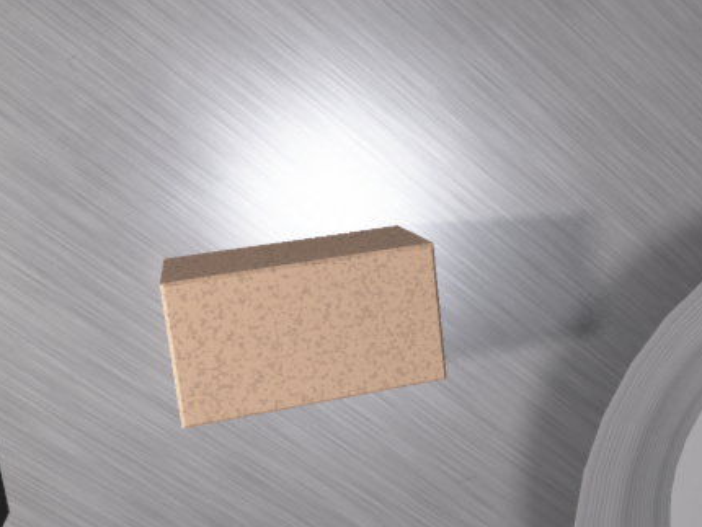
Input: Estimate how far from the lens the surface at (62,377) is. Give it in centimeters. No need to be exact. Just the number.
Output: 20
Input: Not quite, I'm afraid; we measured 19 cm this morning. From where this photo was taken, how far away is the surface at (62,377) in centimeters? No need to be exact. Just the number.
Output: 19
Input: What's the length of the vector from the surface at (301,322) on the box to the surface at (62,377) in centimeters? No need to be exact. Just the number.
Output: 6
